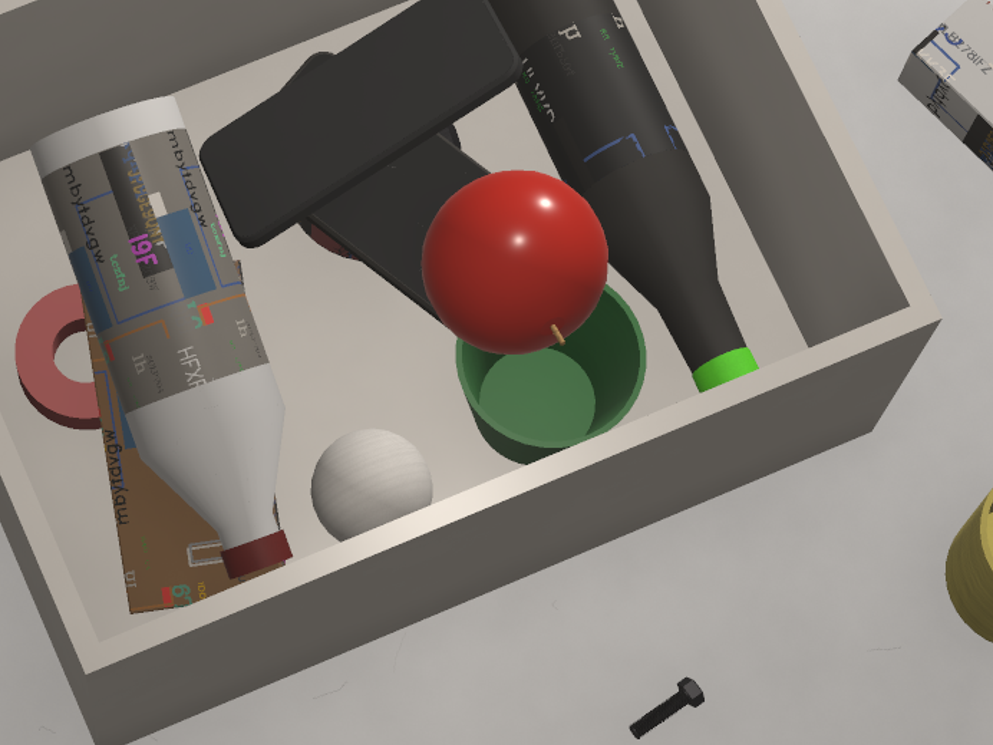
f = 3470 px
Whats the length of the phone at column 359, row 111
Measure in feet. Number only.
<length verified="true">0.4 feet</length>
0.4
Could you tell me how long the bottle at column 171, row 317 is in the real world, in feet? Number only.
0.6
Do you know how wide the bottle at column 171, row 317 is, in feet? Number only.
0.2
